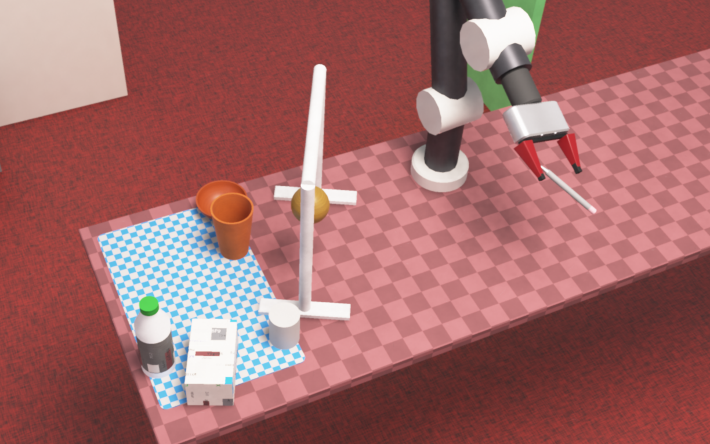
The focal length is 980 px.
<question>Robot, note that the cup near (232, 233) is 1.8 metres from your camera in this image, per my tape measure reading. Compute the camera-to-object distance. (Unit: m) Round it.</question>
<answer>1.8</answer>
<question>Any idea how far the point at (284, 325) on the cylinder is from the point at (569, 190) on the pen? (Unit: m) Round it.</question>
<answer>0.5</answer>
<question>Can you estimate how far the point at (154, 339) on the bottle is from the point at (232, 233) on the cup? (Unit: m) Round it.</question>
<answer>0.3</answer>
